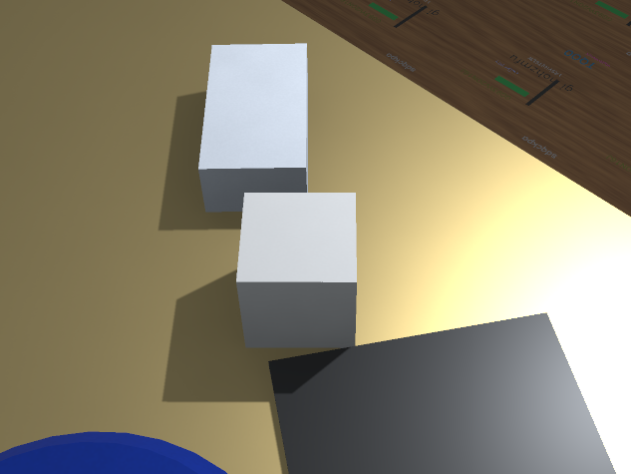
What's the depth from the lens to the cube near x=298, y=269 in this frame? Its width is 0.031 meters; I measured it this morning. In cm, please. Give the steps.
Actual size = 3.1 cm (from the question)
Opposite edges: (237, 270), (356, 270)
Size in the image = 356 - 237 = 119 px
Focal length ≈ 910 px
Depth = focal length × actual size / size in the image = 910 × 3.1 / 119 = 23.7 cm
